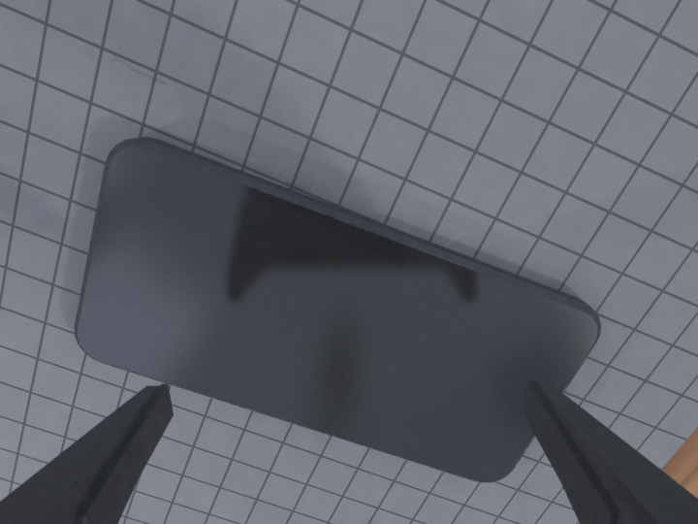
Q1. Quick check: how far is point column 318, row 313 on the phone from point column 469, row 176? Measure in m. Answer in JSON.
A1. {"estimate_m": 0.061}

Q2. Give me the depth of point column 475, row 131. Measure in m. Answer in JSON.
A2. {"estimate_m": 0.126}

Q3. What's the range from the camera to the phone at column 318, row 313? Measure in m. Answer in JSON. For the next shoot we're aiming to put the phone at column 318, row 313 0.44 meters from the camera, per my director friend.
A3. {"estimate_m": 0.137}

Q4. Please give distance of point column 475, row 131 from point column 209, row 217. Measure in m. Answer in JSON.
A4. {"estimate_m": 0.079}

